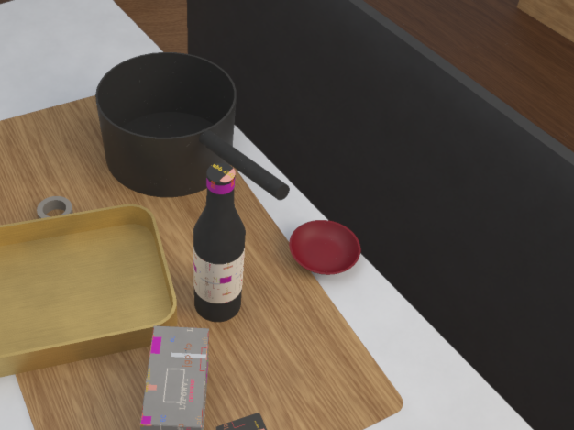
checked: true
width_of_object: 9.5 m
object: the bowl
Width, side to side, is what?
9.5 m can't be right. It looks like about 9.5 cm.
